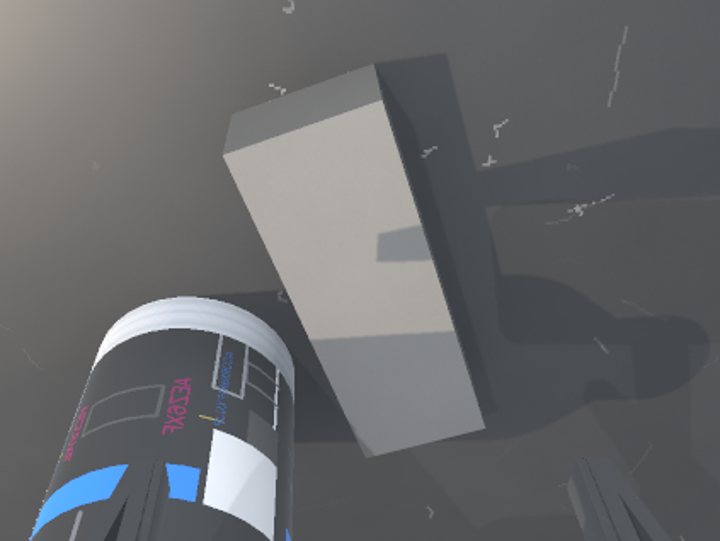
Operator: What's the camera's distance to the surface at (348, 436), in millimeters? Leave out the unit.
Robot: 244
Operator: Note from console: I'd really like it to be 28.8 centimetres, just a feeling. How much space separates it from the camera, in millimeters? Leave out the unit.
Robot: 244
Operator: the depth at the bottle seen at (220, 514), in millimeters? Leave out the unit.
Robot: 151
